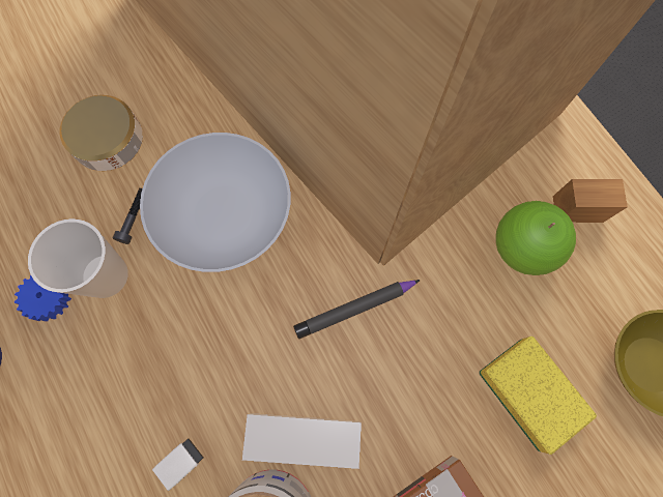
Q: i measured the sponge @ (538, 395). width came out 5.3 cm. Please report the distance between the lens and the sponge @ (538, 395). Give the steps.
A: Physical size = 5.3 cm (from the question)
Edges: (511, 415), (563, 374)
Size in pixels = sqrt((563 - 511)**2 + (415 - 374)**2) = 66 px
Focal length ~ 500 px
Distance = focal length * physical size / size in pixels = 500 * 5.3 / 66 = 40.2 cm
